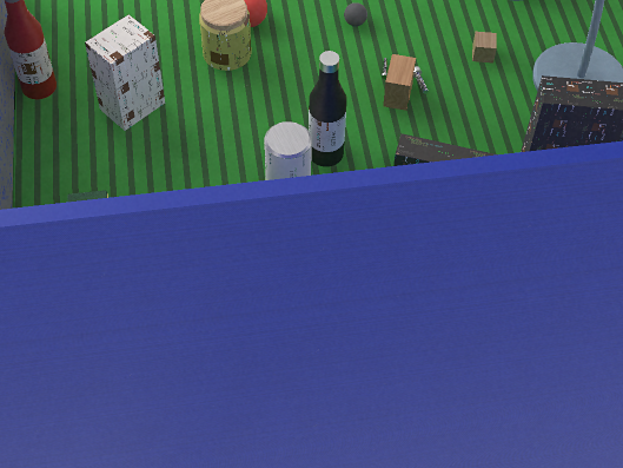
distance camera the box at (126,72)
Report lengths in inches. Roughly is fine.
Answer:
roughly 67 inches
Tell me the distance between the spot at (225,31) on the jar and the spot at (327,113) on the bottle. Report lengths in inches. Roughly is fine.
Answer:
roughly 11 inches
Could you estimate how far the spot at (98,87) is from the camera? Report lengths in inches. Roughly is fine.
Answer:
roughly 70 inches
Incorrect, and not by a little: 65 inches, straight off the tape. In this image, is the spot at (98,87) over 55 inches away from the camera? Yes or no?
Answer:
yes
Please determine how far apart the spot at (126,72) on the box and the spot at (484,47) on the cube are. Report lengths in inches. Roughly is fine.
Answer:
roughly 23 inches
